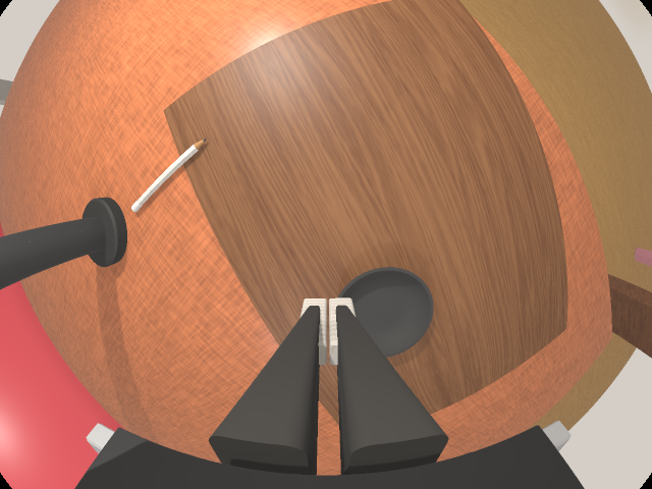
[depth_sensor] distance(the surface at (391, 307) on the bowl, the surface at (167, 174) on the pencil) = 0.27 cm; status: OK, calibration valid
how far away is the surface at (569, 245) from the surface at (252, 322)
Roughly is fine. 0.42 meters.
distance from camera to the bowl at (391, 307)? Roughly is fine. 0.24 meters.
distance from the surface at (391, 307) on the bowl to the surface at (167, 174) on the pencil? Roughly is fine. That 0.27 cm doesn't fit this picture. I'd estimate 0.27 meters.
